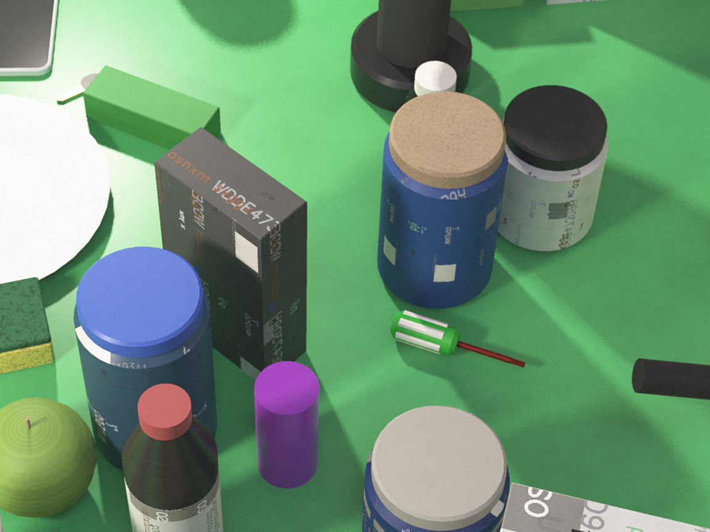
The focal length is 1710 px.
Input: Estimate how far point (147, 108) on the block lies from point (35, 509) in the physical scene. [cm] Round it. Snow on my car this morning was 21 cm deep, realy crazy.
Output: 36
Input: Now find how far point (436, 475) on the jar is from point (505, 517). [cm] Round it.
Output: 13
